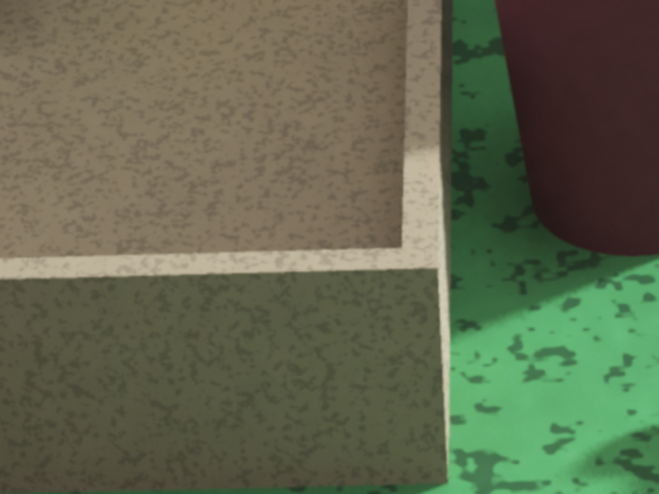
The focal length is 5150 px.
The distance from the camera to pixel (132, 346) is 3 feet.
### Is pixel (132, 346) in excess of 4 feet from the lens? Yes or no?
no

